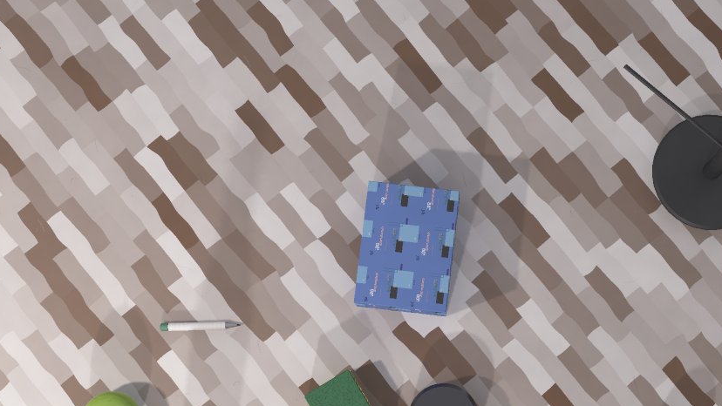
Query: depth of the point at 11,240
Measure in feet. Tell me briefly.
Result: Depth: 6.7 feet.
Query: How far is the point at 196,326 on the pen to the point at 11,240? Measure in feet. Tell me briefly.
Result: ~0.8 feet
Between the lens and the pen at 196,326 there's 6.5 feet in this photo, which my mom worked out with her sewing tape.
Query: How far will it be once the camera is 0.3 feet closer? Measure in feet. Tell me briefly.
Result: It works out to 6.2 feet.
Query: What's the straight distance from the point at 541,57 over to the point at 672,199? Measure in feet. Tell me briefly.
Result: It comes to 0.8 feet.
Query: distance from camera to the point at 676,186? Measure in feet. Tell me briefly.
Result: It's 6.5 feet away.
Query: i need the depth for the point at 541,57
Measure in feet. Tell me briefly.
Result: 6.6 feet.
